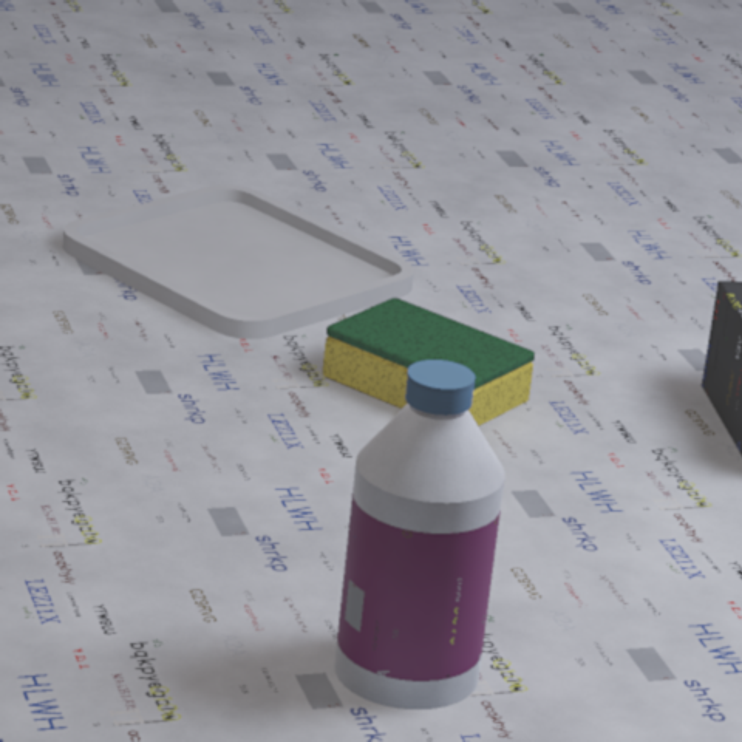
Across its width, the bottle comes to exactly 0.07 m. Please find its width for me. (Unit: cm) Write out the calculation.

Physical size = 7.0 cm (given)
There's nothing to calculate: the width is 7.0 cm.
